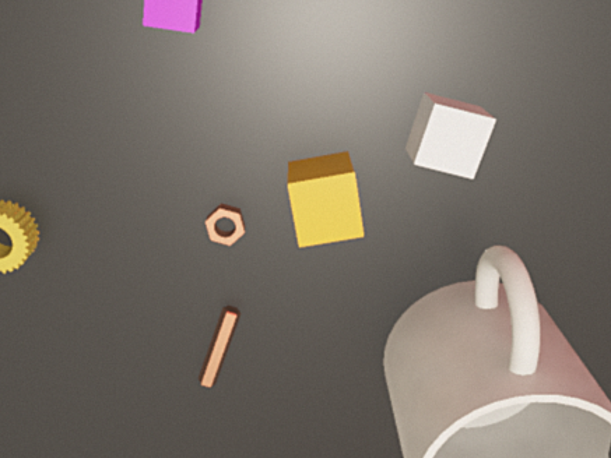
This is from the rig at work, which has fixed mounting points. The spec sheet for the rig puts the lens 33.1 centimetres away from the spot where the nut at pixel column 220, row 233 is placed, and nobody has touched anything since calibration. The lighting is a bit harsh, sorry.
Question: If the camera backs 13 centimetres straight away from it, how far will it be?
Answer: 46.1 centimetres

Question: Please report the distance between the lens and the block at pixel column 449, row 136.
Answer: approx. 29.6 centimetres

